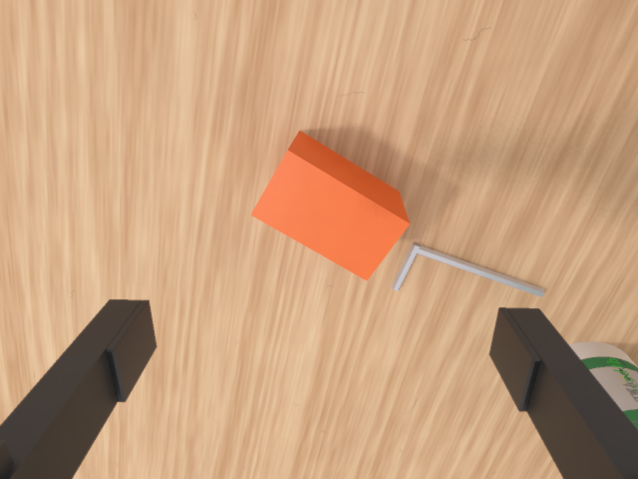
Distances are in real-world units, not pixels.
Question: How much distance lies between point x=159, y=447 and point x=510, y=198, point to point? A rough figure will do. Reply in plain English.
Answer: Straight-line distance, point x=159, y=447 to point x=510, y=198: 32 centimetres.

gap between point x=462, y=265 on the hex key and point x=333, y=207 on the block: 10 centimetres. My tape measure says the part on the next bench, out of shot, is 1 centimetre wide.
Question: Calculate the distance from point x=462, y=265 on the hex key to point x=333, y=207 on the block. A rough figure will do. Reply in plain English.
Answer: The Euclidean distance from point x=462, y=265 on the hex key to point x=333, y=207 on the block measures 10 centimetres.

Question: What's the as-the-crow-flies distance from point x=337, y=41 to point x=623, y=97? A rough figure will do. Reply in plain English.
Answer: The vector from point x=337, y=41 to point x=623, y=97 has a length of 15 centimetres.

